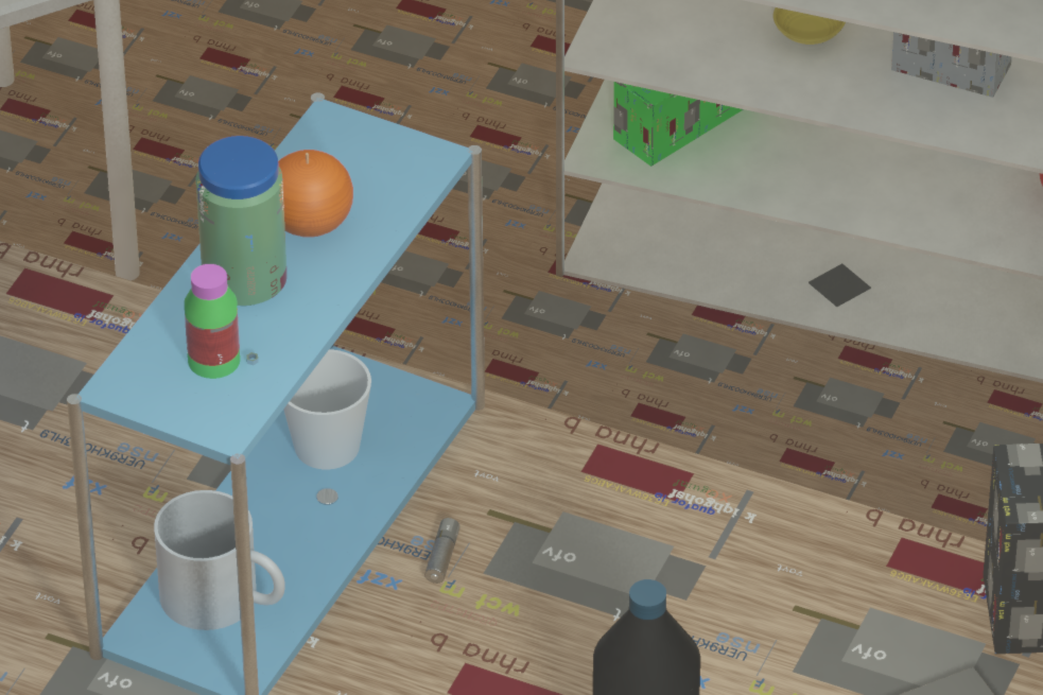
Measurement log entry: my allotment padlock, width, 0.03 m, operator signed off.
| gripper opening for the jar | 0.07 m |
